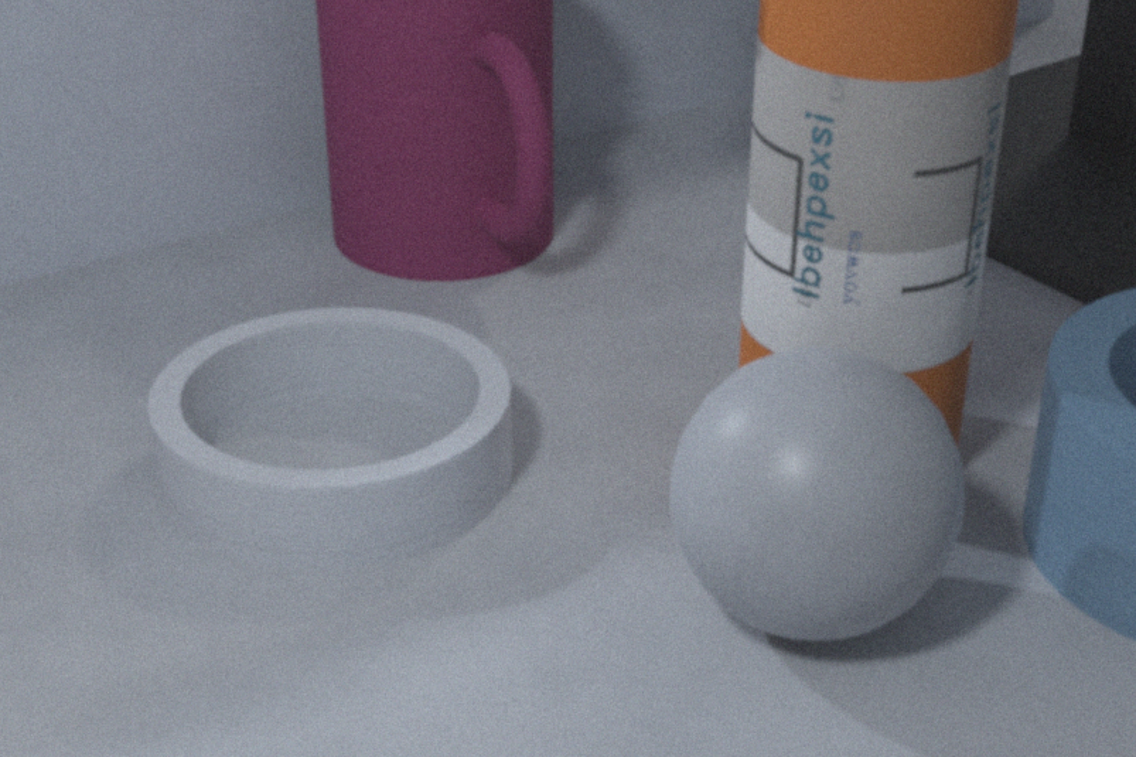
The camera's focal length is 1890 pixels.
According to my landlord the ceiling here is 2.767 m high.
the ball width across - 0.064 m
